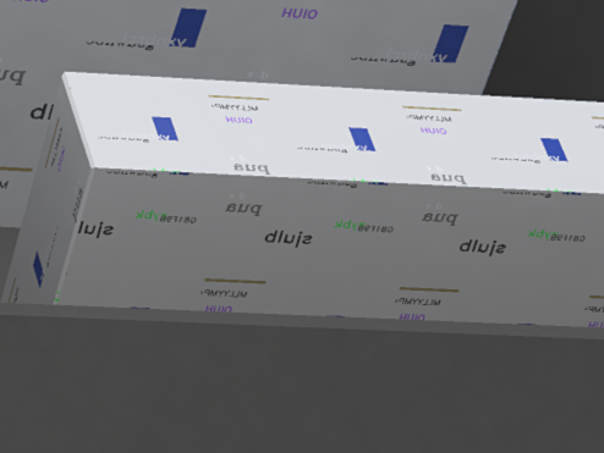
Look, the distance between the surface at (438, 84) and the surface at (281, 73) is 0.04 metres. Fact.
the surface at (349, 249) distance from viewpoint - 1.08 metres
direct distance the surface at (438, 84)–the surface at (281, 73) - 0.04 metres
